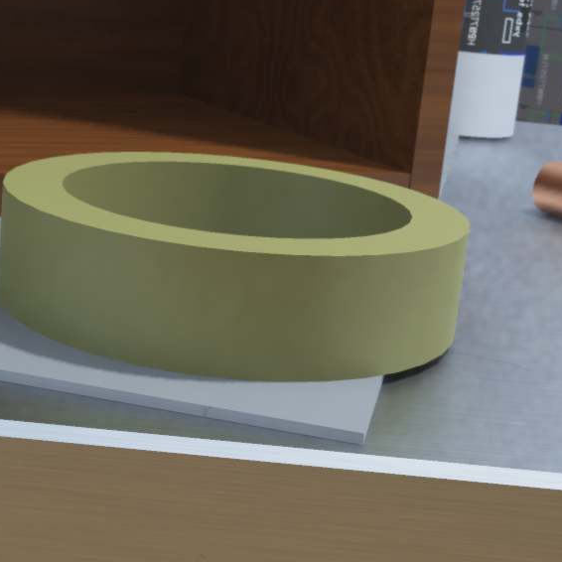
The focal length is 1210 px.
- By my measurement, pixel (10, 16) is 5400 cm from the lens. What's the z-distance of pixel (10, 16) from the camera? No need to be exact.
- 5400 cm can't be right. It looks like about 48 cm.
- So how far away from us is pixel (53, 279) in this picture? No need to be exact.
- Approximately 23 cm.
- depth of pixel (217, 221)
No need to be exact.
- Approximately 30 cm.
